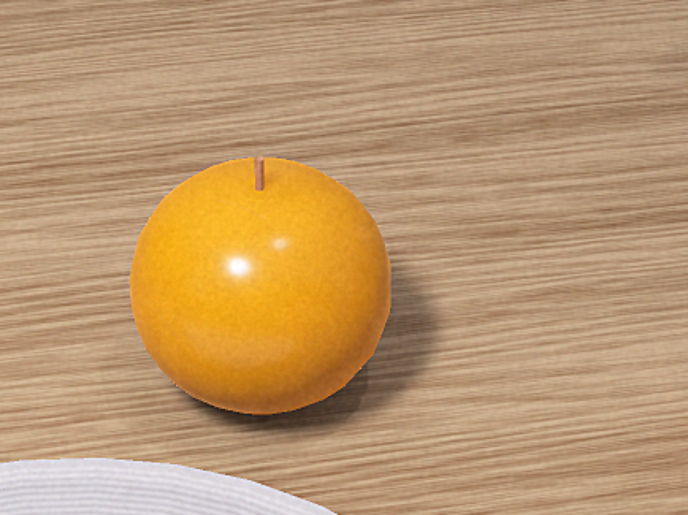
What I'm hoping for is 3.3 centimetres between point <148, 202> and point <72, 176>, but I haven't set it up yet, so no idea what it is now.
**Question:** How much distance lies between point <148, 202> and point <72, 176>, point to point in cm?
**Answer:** 2.9 centimetres

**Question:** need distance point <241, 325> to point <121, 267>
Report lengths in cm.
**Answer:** 10.7 centimetres

